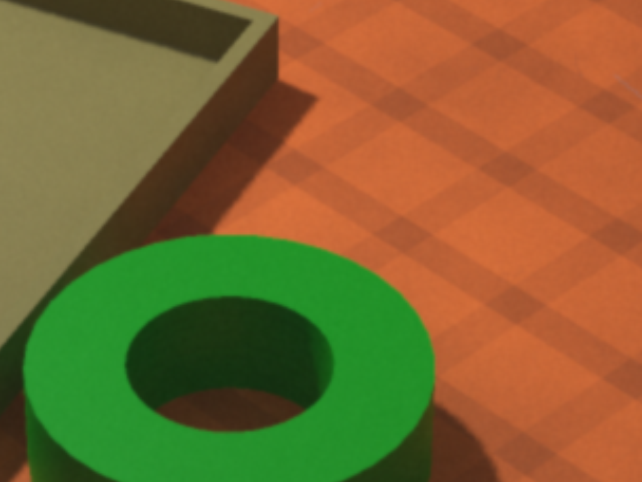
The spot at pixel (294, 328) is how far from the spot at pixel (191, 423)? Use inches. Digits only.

0.9

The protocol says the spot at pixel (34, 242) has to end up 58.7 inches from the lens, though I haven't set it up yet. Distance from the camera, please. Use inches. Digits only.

24.2

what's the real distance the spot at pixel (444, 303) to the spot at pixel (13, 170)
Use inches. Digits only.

3.1

